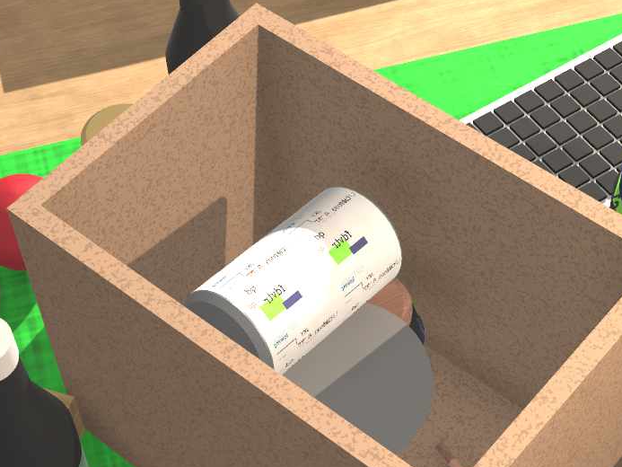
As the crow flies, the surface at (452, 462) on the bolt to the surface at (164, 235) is 22.8 cm.
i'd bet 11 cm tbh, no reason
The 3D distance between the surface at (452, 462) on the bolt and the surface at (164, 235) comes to 22.8 cm.
